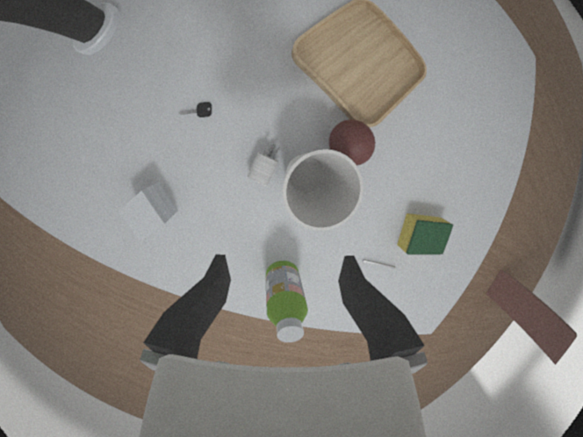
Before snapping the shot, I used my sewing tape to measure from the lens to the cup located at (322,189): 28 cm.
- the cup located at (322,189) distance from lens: 28 cm
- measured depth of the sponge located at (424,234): 30 cm
